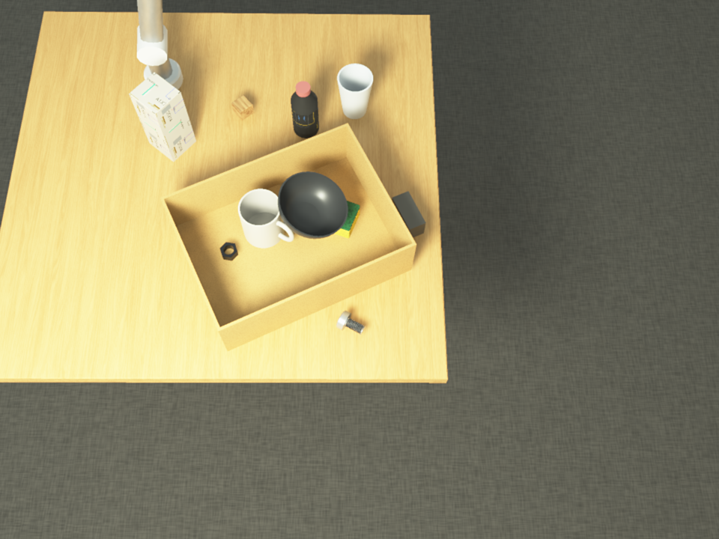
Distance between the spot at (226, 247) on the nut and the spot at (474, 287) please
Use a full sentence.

The direct distance between the spot at (226, 247) on the nut and the spot at (474, 287) works out to 118 cm.

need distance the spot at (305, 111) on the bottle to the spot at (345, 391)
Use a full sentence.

The 3D distance between the spot at (305, 111) on the bottle and the spot at (345, 391) comes to 107 cm.

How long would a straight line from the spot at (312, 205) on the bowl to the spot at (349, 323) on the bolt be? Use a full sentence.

The Euclidean distance from the spot at (312, 205) on the bowl to the spot at (349, 323) on the bolt measures 25 cm.

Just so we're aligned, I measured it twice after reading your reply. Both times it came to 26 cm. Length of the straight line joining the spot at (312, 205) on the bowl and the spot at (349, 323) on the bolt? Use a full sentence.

The vector from the spot at (312, 205) on the bowl to the spot at (349, 323) on the bolt has a length of 26 cm.

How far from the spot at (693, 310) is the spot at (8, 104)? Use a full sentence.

The segment joining the spot at (8, 104) and the spot at (693, 310) has a length of 257 cm.

